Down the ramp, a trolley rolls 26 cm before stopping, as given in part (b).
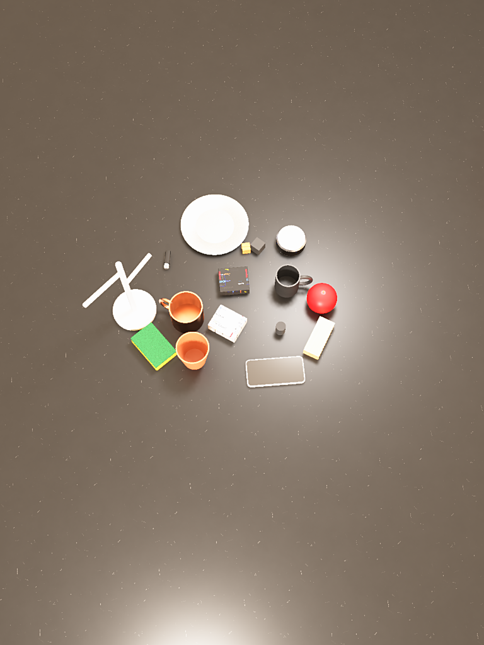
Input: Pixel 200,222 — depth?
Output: 217 cm
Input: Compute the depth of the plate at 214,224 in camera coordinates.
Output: 217 cm
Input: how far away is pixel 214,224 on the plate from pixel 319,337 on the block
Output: 46 cm
